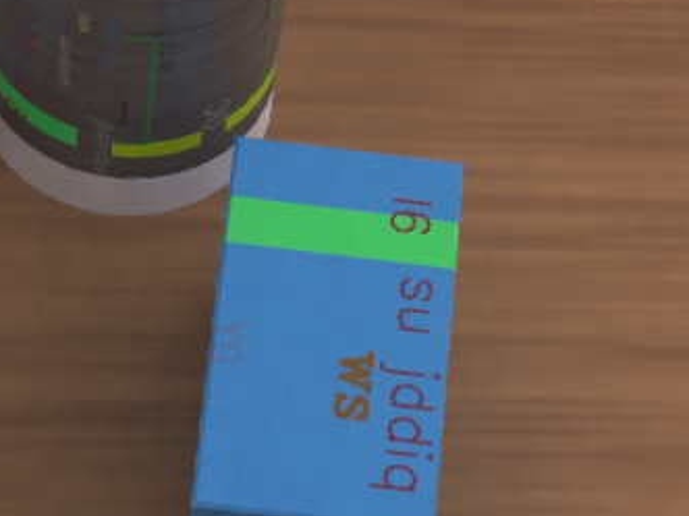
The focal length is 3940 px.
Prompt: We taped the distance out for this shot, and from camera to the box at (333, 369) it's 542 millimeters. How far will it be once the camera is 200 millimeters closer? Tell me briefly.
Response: That would be 342 millimeters.

